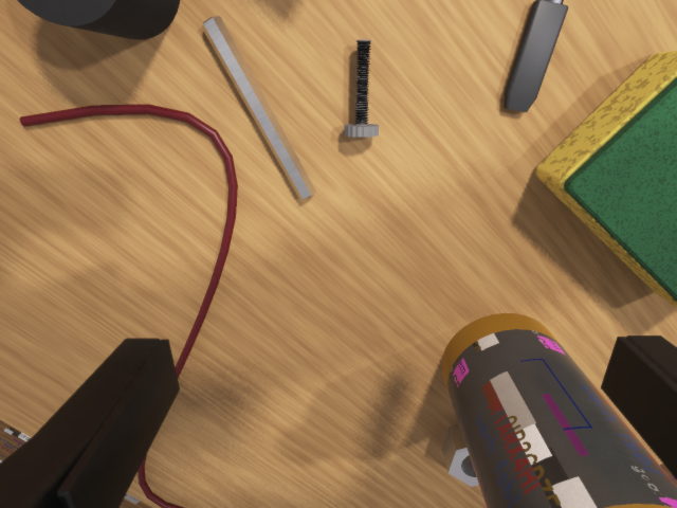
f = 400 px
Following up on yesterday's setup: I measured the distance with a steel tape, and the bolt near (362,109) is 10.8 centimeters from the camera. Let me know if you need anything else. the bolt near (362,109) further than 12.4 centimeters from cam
no
